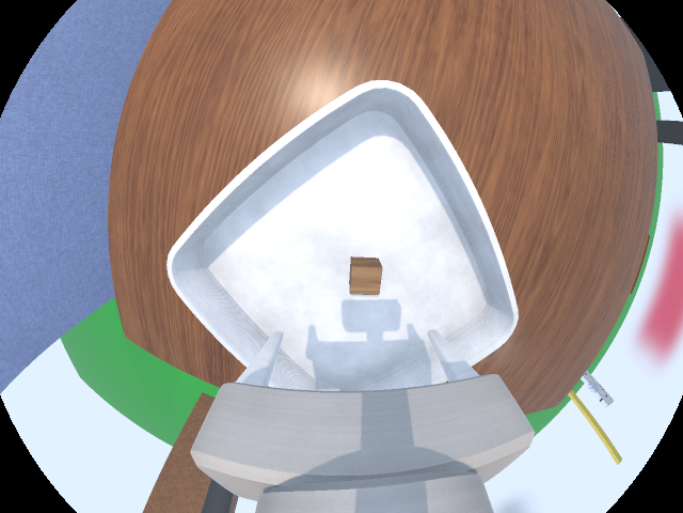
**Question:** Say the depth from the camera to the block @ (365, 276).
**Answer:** ~20 centimetres.

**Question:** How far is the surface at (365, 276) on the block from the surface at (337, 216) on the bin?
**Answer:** ~6.1 centimetres.

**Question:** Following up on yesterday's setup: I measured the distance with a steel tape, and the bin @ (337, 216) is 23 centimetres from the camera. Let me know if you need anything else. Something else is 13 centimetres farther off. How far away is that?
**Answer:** 36 centimetres.

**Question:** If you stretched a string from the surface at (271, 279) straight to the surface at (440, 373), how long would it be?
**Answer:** ~23.2 centimetres.

